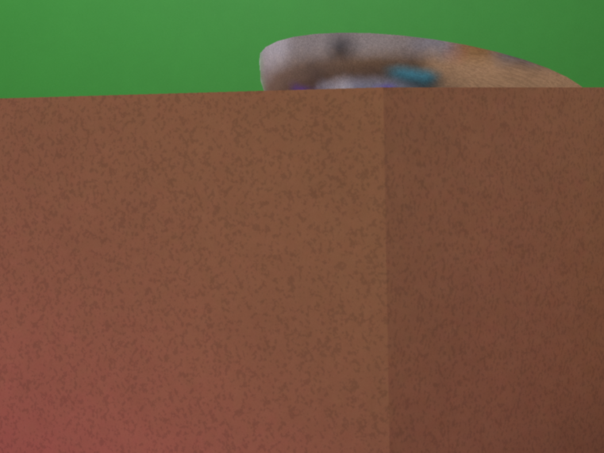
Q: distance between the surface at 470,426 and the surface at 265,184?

About 8.8 cm

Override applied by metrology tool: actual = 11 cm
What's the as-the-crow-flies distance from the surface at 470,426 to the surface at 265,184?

11 cm

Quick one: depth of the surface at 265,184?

About 47.3 cm

